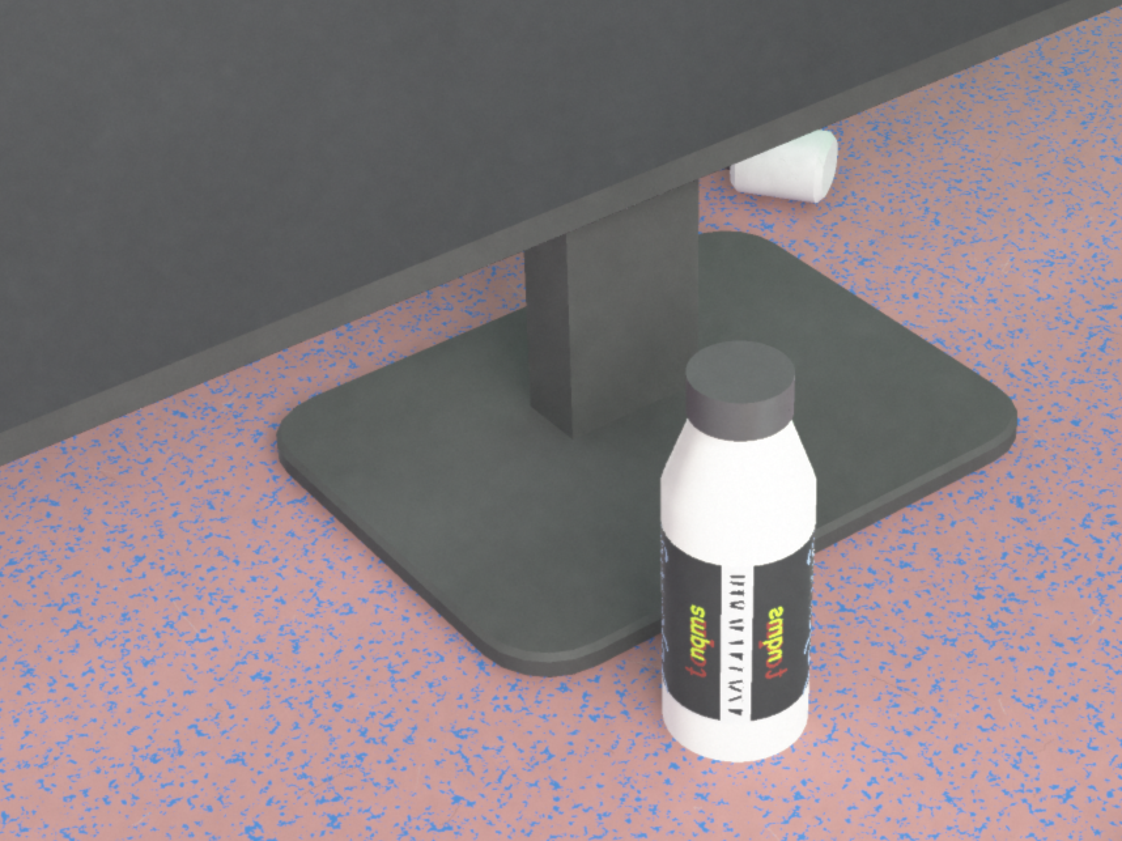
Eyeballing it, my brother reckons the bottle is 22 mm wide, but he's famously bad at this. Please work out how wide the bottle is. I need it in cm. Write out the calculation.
Depth ≈ 70.9 cm
Opposite edges: (662, 551), (814, 551)
Apparent span = 814 - 662 = 152 px
Focal length ≈ 2490 px
True span = depth × apparent span / focal length = 70.9 × 152 / 2490 = 4.3 cm
